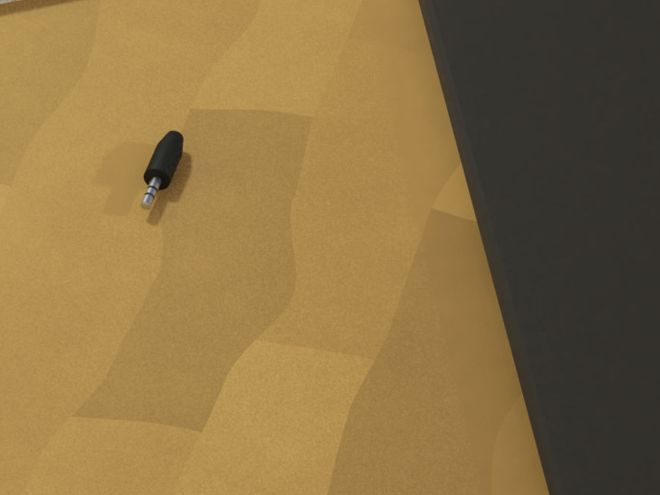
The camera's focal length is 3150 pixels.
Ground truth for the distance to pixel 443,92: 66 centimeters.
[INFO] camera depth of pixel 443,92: 66 centimeters
